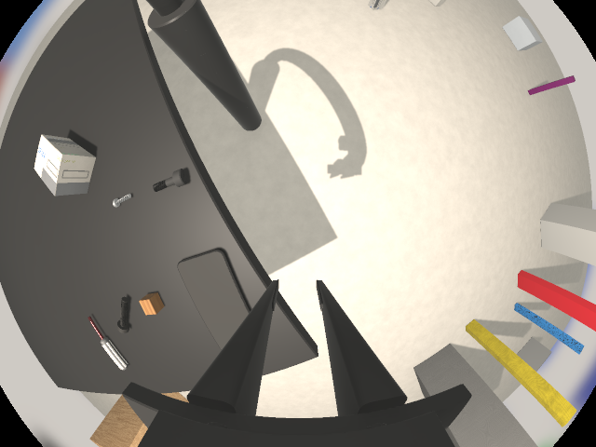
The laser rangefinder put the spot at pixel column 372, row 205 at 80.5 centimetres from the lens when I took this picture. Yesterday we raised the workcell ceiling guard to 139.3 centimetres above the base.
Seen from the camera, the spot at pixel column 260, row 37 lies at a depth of 68.5 centimetres.
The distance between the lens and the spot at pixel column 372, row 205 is 80.5 centimetres.
